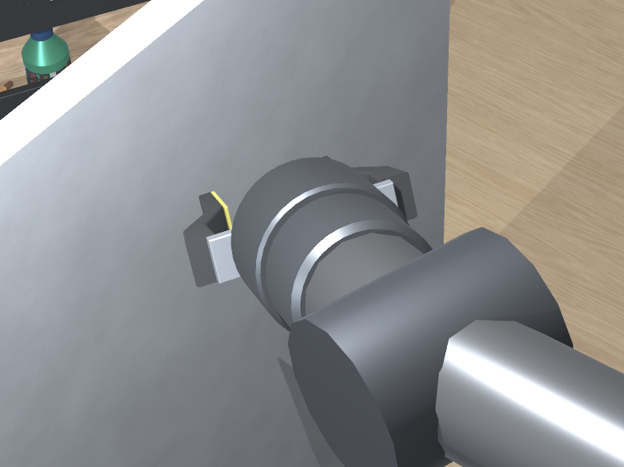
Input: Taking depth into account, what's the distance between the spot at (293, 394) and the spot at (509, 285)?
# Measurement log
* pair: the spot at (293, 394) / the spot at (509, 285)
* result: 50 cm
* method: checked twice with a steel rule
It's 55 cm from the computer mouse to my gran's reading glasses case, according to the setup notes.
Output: 50 cm.
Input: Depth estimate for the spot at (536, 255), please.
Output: 255.7 cm.
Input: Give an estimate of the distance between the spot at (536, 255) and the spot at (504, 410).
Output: 192 cm.
